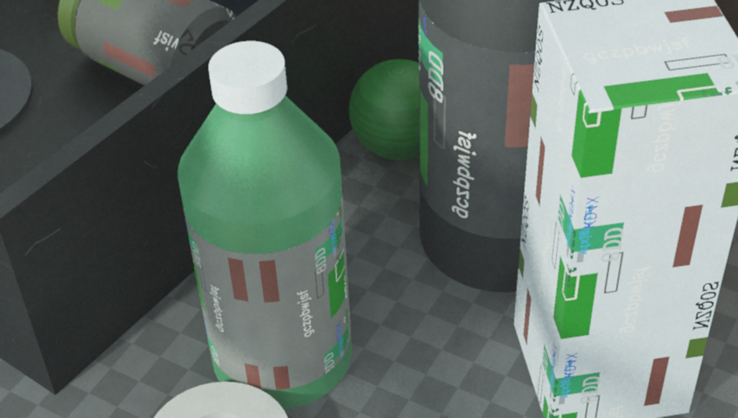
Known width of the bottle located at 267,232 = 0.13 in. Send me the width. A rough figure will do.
0.13 in can't be right. It looks like about 3 in.
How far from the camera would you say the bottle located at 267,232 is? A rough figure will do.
About 20 in
